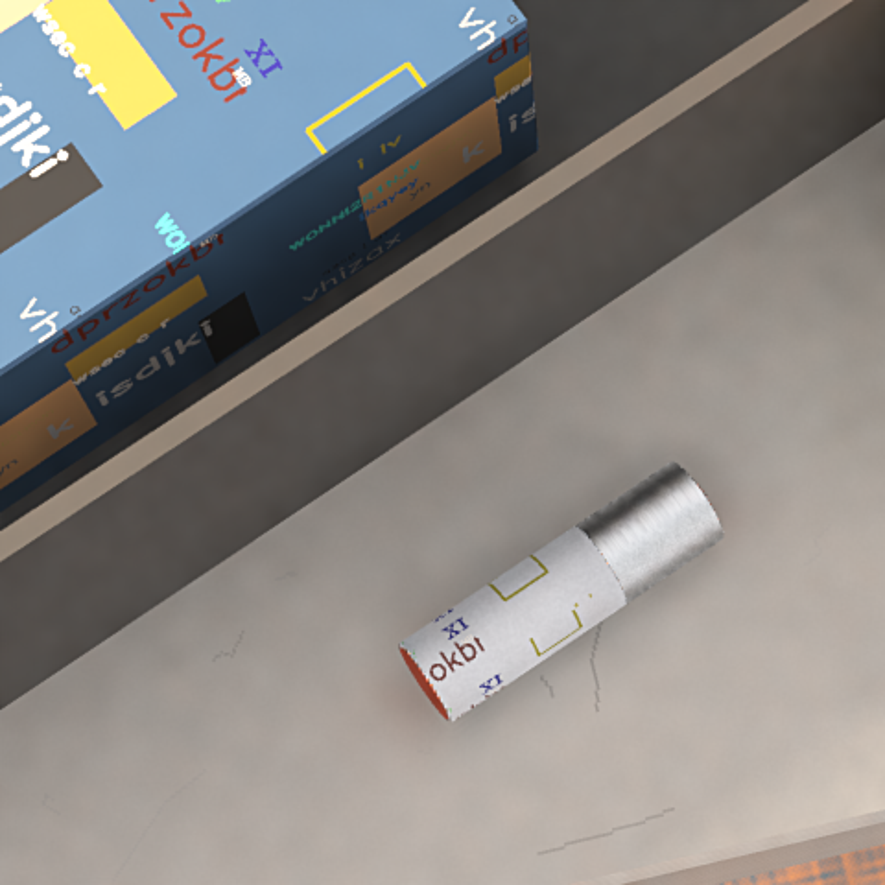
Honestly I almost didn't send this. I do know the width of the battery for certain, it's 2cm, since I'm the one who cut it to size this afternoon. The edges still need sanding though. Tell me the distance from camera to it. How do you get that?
Physical size ≈ 2.0 cm (as stated)
Endpoints: (536, 551), (588, 628)
Size in pixels = √((588 − 536)² + (628 − 551)²) = 93 px
Focal length ≈ 3160 px
Distance from the camera = focal length × physical size / size in pixels = 3160 × 2.0 / 93 = 68.0 cm
